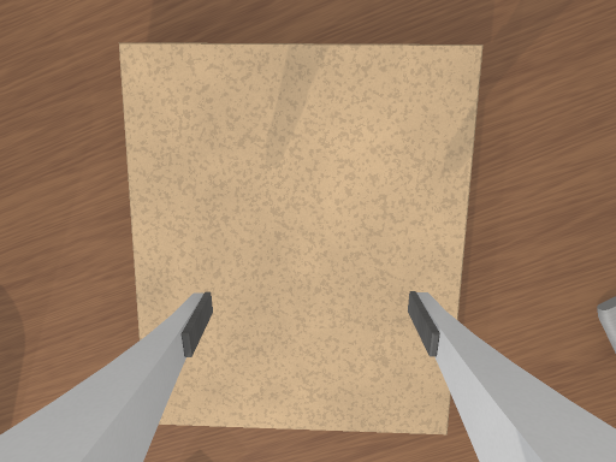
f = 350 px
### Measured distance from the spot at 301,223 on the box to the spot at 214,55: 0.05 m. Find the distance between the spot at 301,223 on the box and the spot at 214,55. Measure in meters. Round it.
0.05 m

